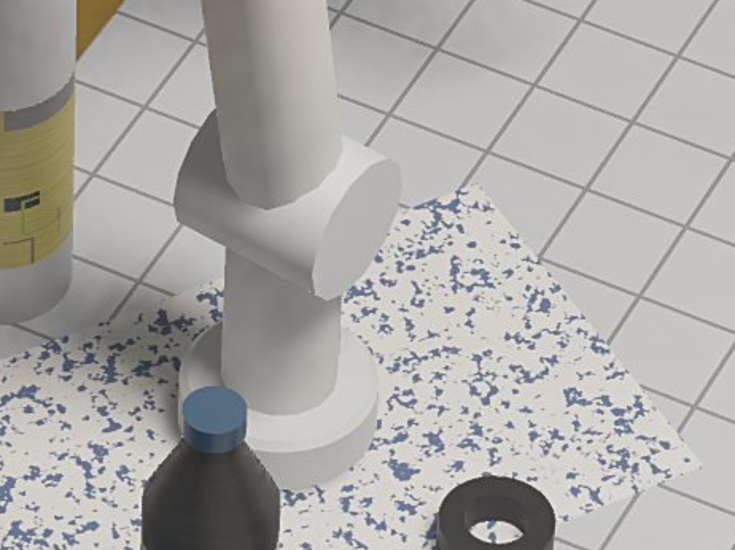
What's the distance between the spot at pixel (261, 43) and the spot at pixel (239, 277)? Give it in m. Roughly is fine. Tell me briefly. Around 0.2 m, point to point.
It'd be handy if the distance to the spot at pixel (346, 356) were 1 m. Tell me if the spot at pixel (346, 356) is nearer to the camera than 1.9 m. no
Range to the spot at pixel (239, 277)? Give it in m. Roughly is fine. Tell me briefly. Somewhere near 3.2 m.
